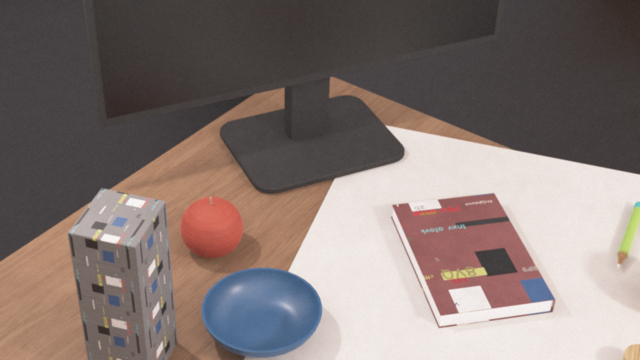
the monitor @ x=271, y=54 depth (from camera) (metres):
1.282
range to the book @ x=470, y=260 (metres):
1.188
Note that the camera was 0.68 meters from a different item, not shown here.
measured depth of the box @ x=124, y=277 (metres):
0.955
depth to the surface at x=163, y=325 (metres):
1.044
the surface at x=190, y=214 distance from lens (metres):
1.179
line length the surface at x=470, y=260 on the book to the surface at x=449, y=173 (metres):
0.197
